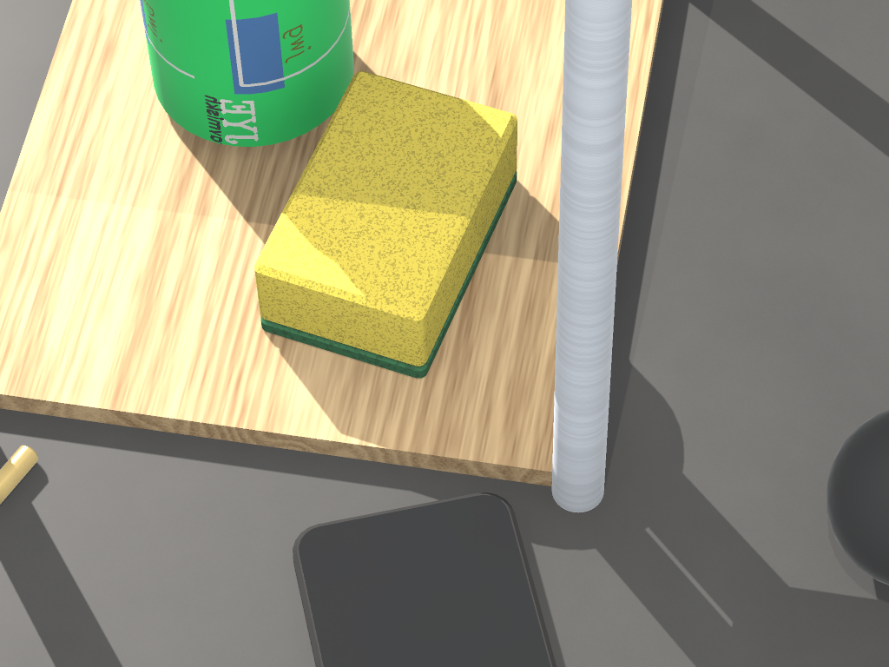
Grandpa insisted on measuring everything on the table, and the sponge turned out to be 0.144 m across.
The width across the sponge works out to 0.144 m.
